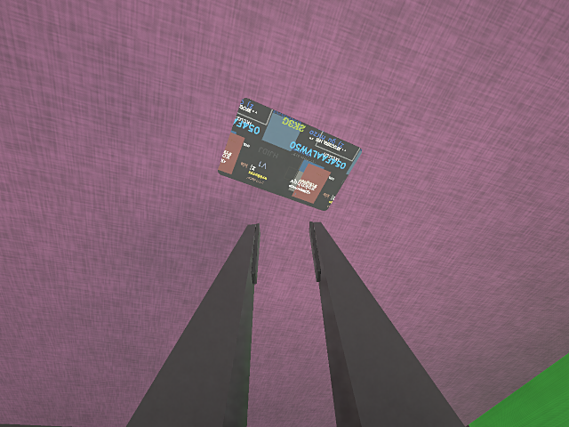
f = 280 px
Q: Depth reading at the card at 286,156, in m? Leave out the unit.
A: 0.191
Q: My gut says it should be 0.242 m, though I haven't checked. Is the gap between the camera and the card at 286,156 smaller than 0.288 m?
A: yes
